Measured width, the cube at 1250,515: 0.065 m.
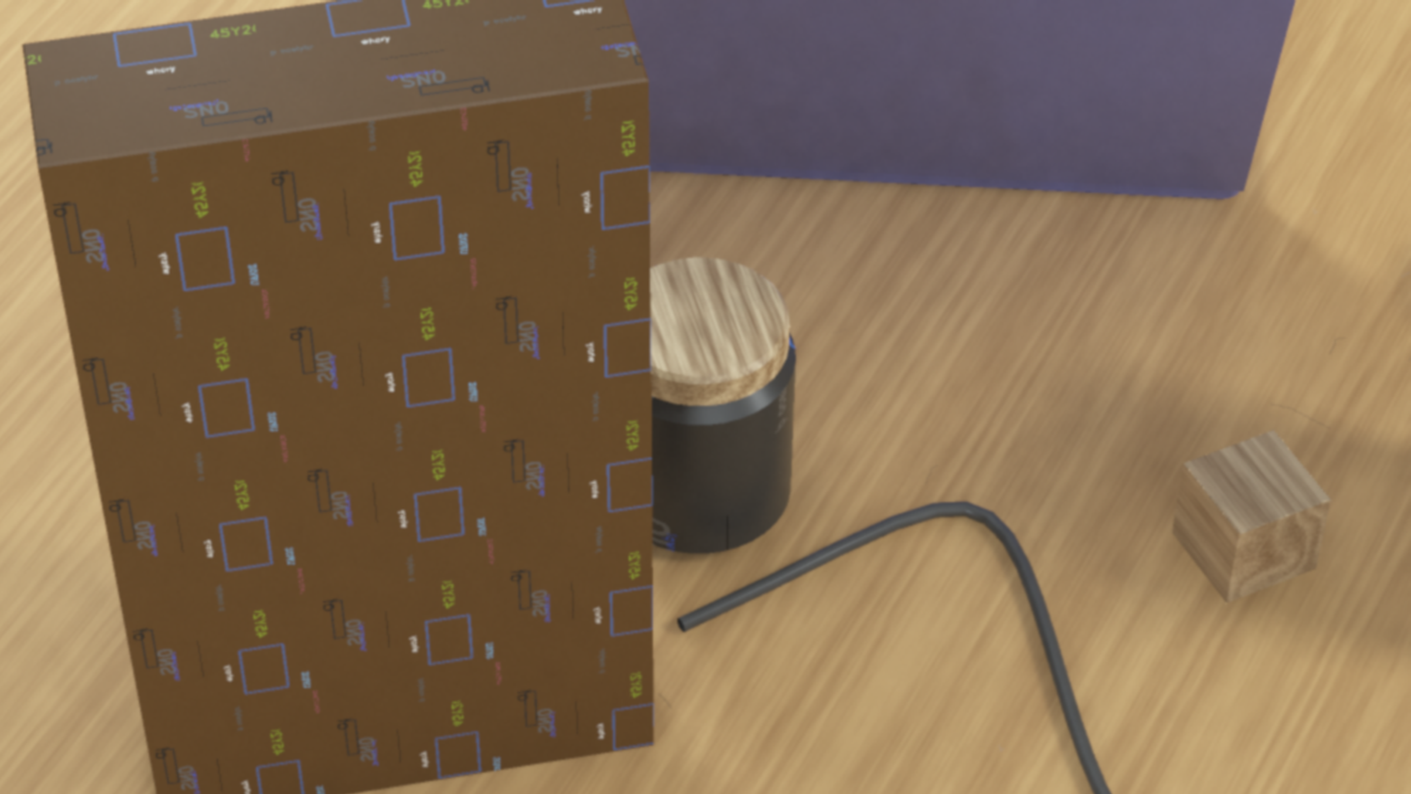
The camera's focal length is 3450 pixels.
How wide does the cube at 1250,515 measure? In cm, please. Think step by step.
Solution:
Physical span = 6.5 cm, as given
There's nothing to calculate: the width is 6.5 cm.
